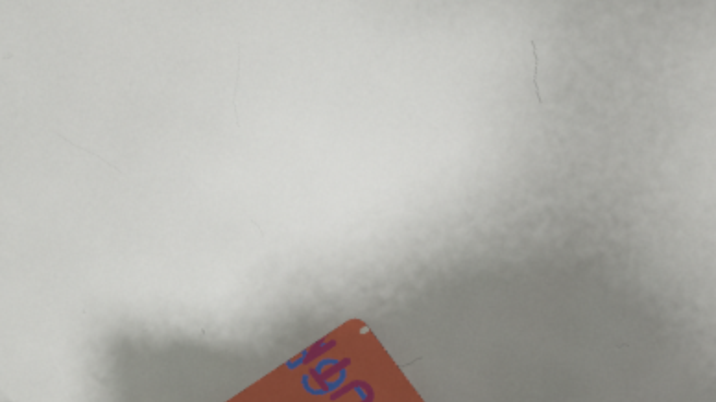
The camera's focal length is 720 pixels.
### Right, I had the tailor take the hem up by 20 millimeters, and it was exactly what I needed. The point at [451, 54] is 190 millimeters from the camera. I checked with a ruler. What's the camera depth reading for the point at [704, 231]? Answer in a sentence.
The distance between the lens and the point at [704, 231] is 192 millimeters.

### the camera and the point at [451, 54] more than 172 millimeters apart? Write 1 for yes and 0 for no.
1

